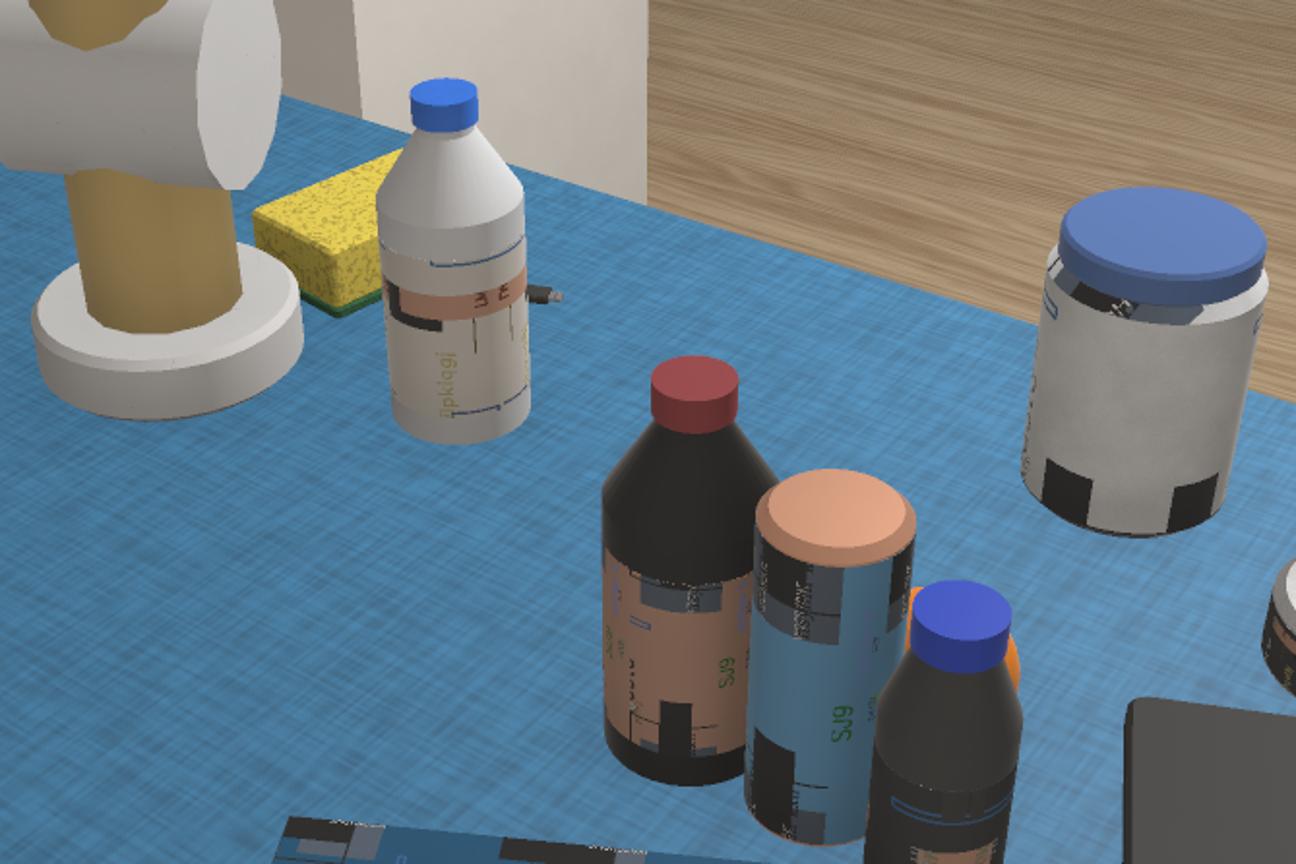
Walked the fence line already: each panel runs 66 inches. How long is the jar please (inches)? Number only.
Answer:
5.8
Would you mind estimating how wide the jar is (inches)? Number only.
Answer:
3.4
